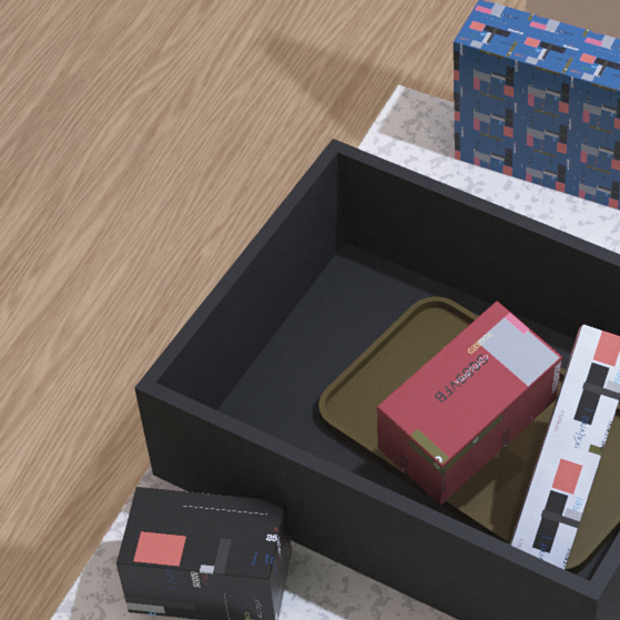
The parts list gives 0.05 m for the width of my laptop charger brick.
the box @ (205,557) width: 0.13 m
